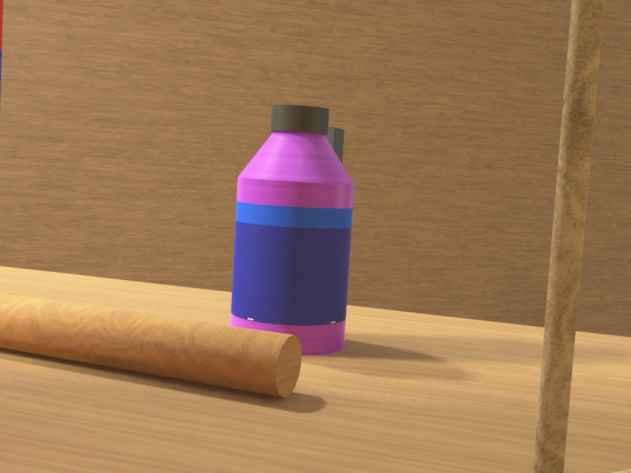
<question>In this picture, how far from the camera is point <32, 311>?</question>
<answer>Somewhere near 36.5 cm.</answer>
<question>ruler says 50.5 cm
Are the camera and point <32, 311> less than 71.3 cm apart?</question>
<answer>yes</answer>
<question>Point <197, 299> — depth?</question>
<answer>76.8 cm.</answer>
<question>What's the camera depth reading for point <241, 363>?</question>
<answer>Depth: 44.6 cm.</answer>
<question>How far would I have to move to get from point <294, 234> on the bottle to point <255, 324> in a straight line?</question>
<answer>It comes to 6.9 cm.</answer>
